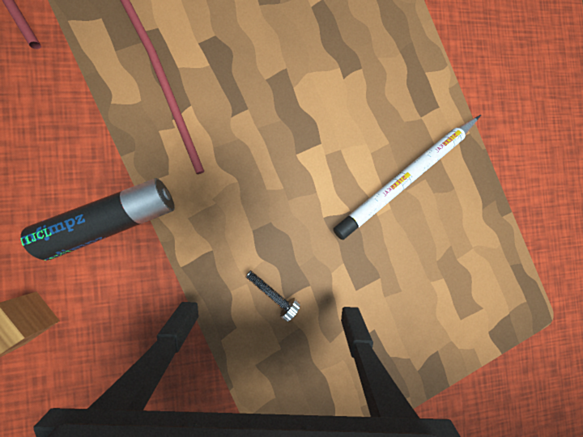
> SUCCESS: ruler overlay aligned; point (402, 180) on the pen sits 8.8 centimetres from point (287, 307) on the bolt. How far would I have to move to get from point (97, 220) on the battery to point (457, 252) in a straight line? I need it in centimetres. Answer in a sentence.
I get 18.2 centimetres.
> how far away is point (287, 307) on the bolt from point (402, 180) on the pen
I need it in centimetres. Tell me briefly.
Straight line: 8.8 centimetres.
